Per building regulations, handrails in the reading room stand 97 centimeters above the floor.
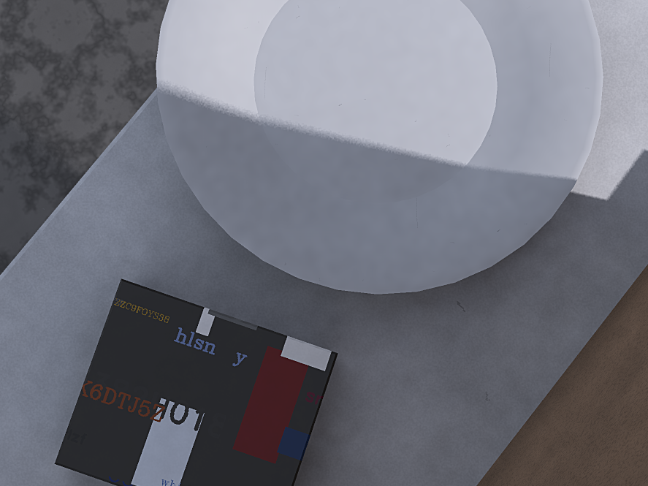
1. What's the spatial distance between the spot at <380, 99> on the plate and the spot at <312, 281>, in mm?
approx 80 millimetres
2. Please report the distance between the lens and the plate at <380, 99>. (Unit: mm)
Roughly 537 millimetres from the viewpoint.
